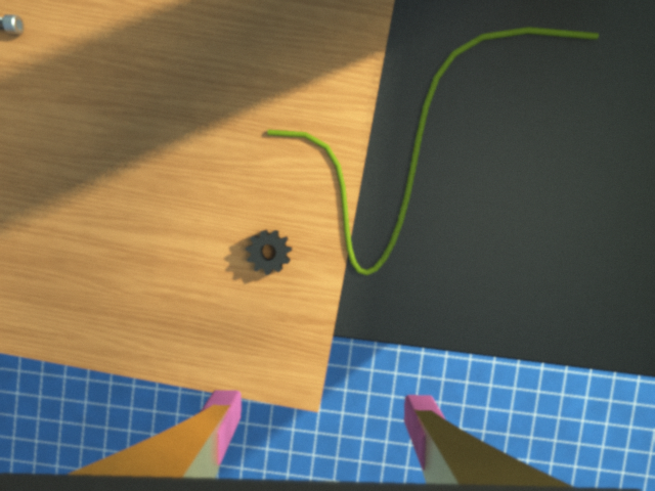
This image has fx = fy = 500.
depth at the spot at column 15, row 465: 120.4 centimeters.
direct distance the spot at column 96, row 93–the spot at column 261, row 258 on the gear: 16.3 centimeters.
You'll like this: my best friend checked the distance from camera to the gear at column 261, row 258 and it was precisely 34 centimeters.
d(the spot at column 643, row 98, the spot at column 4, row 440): 144.4 centimeters.
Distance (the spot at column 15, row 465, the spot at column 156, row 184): 121.8 centimeters.
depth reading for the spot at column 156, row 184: 35.3 centimeters.
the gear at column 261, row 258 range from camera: 34 centimeters.
